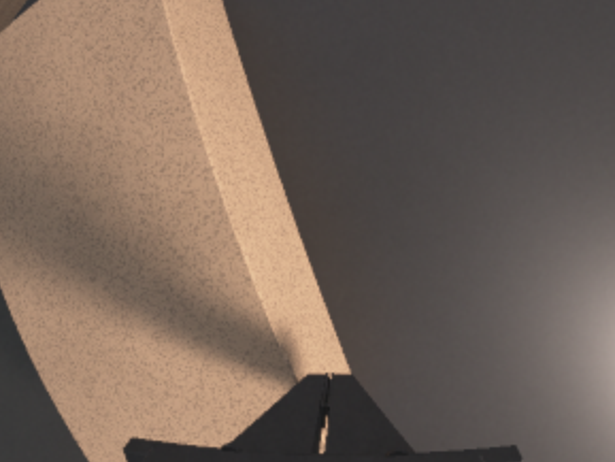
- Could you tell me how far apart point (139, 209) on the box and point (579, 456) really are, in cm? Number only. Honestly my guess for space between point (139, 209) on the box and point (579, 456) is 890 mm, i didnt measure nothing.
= 25.8
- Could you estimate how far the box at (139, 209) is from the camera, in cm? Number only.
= 12.9
